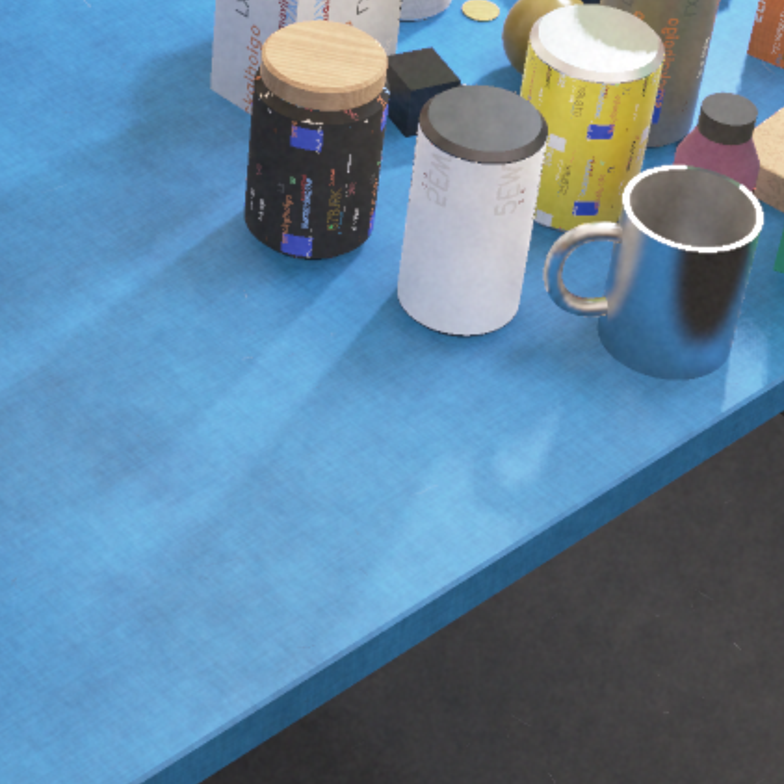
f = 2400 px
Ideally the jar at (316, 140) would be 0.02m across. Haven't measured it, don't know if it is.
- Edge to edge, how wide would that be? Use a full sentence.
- The true width of the jar at (316, 140) is 0.07m.
